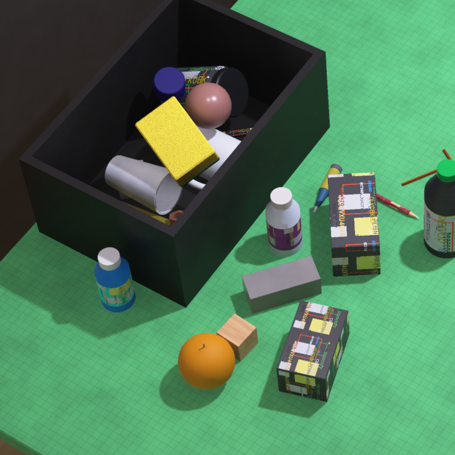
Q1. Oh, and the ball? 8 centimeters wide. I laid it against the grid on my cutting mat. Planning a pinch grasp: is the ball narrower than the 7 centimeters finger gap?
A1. no

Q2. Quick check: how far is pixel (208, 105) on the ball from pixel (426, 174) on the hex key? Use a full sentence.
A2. Between pixel (208, 105) on the ball and pixel (426, 174) on the hex key, the distance is 44 centimeters.

